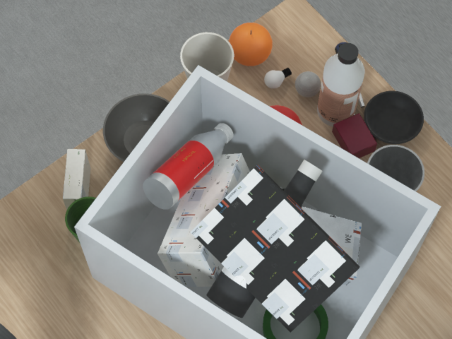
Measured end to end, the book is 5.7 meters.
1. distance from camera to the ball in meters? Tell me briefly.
Its depth is about 1.74 meters.
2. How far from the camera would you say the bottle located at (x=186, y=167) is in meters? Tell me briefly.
Around 1.53 meters.
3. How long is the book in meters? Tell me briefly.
5.7 meters can't be right. It looks like about 0.19 meters.
